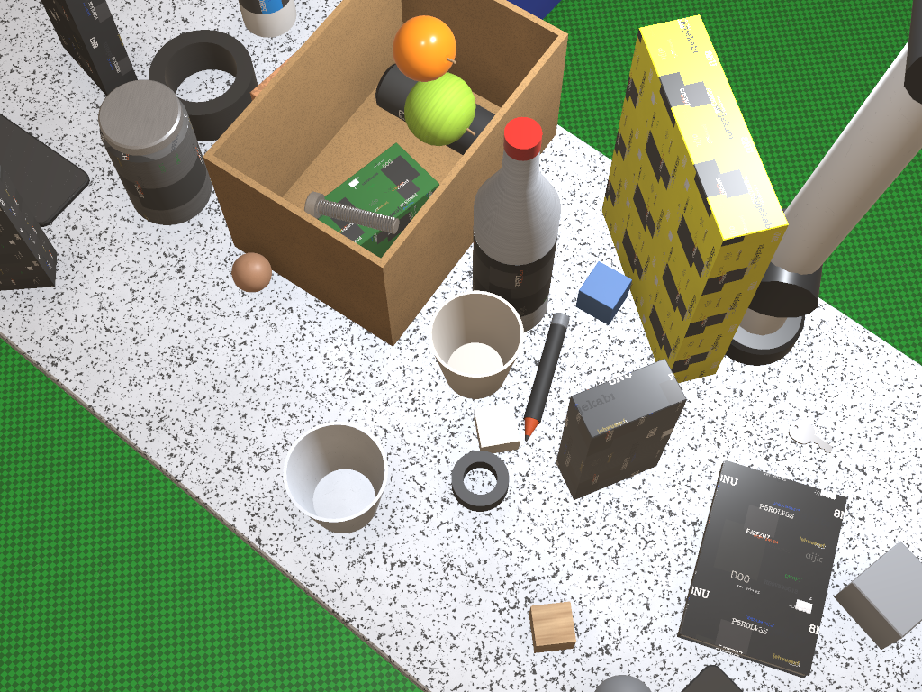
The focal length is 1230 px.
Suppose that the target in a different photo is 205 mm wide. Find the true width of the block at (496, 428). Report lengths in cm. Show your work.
Distance: about 116.2 cm
Endpoints: (477, 432), (516, 425)
Span in the image = sqrt((516 - 477)^2 + (432 - 425)^2) = 40 px
Physical span = distance * span in the image / focal length = 116.2 * 40 / 1230 = 3.8 cm
